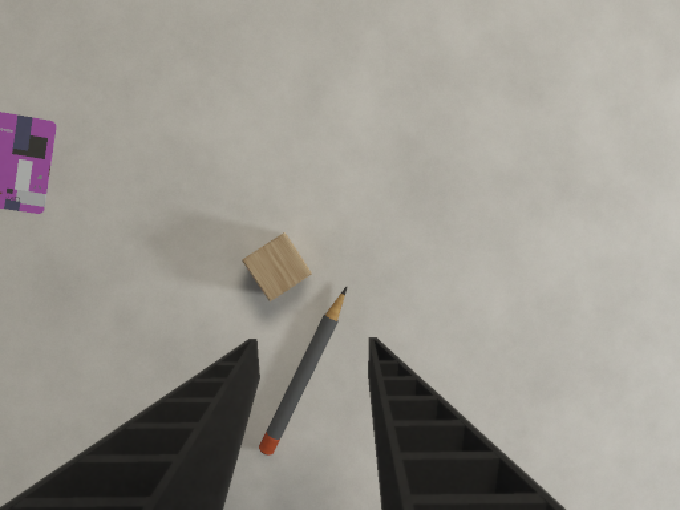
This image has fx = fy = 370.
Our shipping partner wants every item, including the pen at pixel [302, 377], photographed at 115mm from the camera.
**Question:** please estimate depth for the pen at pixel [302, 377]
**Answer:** 220mm

